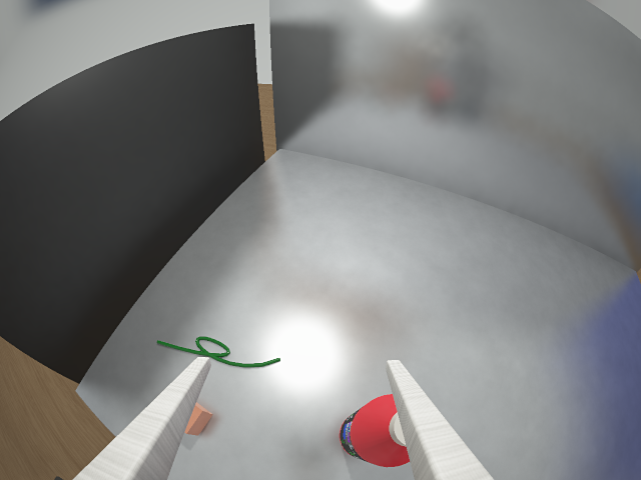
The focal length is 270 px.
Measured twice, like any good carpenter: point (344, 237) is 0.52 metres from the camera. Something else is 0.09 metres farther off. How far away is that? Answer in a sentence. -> That would be 0.61 metres.
